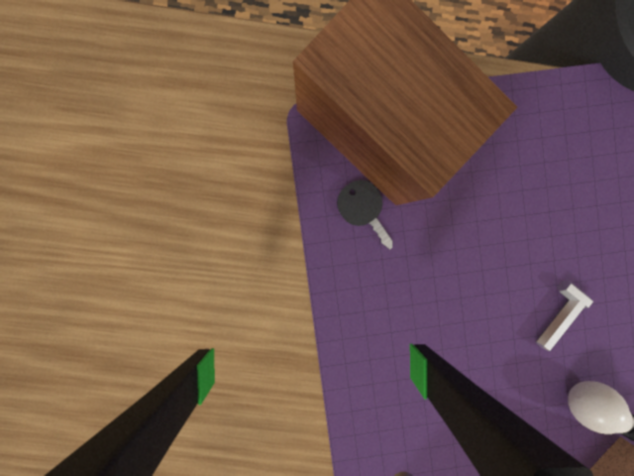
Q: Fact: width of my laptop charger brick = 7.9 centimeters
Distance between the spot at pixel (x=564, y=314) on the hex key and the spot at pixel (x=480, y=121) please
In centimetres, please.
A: Roughly 14 centimeters in a straight line.
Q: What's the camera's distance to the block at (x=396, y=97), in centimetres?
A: Roughly 13.9 centimeters.
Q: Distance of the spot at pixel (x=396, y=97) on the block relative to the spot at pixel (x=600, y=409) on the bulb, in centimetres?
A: 20.6 centimeters
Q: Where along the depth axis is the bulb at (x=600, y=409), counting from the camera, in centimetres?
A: 18.3 centimeters, roughly.
